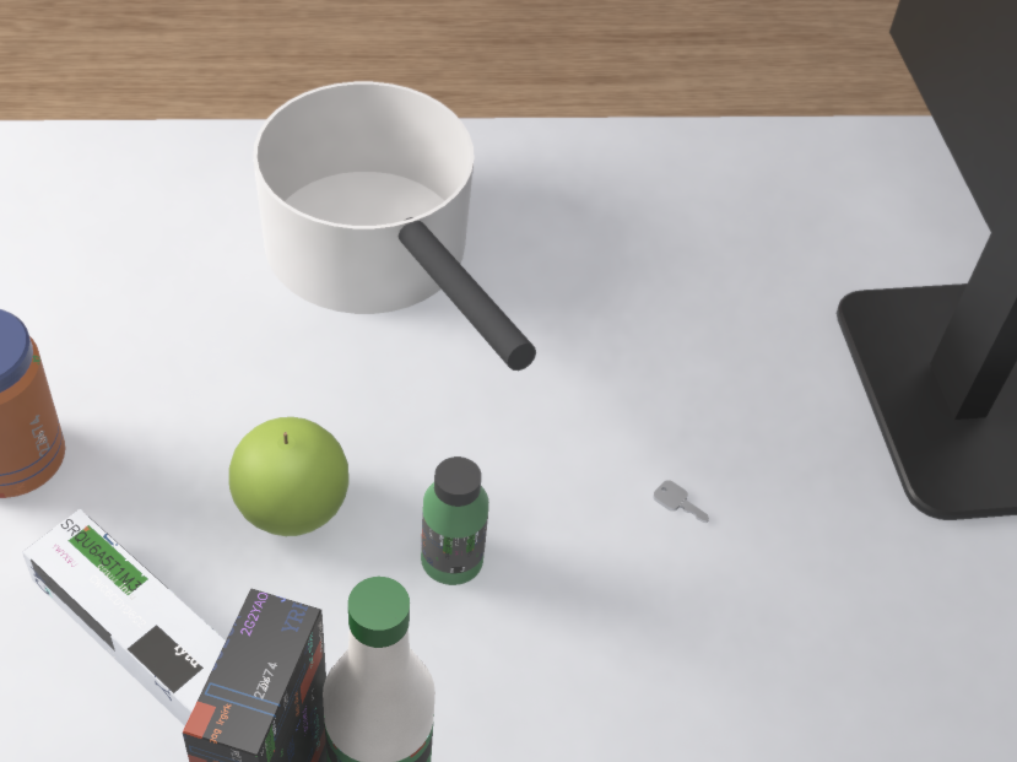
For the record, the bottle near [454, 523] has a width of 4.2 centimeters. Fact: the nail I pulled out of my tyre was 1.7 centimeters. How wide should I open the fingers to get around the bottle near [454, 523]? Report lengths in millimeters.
42
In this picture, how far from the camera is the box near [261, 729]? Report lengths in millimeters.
678
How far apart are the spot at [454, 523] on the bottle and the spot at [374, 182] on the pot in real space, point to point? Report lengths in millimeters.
406
